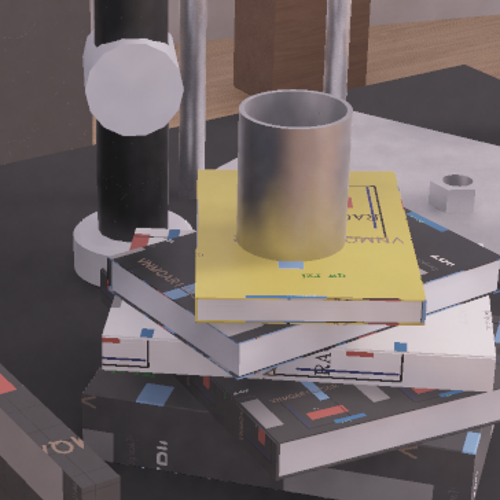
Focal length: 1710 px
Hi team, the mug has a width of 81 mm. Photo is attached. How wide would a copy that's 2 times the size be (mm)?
162 mm

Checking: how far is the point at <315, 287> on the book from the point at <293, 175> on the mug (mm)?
84 mm

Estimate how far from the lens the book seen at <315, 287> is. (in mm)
1236 mm

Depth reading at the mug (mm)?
1243 mm

